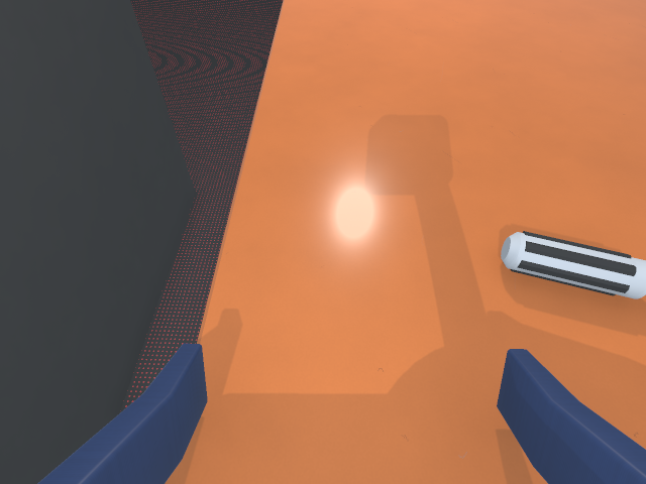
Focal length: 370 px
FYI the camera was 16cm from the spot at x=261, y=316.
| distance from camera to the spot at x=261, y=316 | 16cm |
